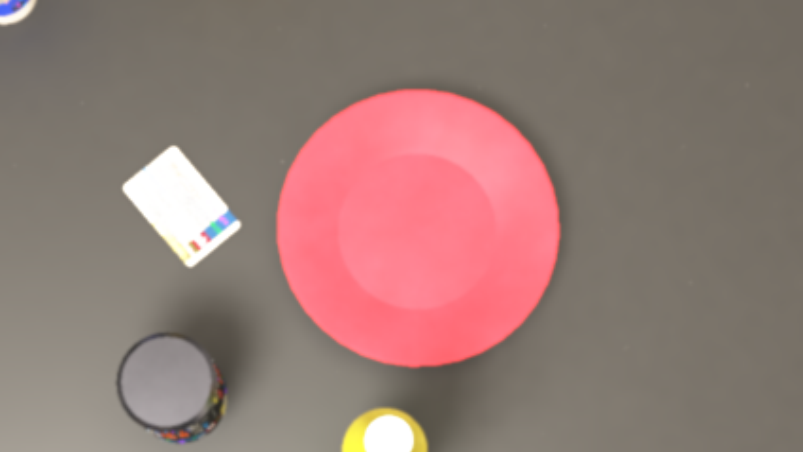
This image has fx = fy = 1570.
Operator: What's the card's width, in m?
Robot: 0.051 meters.
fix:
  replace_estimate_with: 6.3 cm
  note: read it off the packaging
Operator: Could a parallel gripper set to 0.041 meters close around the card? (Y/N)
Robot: N.
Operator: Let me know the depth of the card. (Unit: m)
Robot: 1.585 meters.
